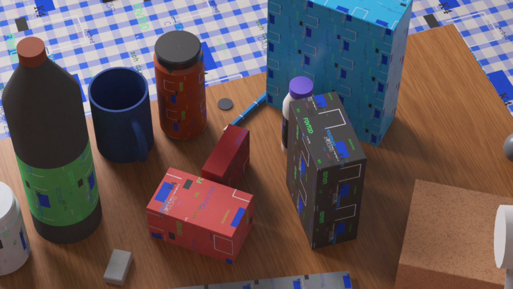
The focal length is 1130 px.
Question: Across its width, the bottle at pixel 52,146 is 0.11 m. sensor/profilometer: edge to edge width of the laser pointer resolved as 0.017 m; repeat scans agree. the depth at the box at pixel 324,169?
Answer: approximately 1.65 m

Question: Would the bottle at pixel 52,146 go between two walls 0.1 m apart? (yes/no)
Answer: no

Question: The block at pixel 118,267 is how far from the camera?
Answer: approximately 1.77 m

